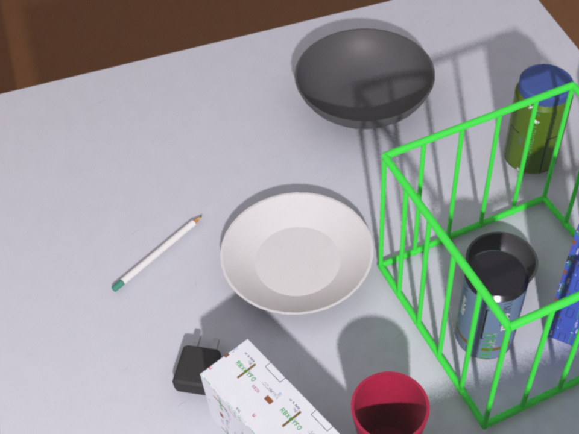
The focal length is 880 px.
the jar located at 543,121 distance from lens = 1.069 m
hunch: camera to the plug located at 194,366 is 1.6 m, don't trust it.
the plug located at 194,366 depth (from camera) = 0.97 m
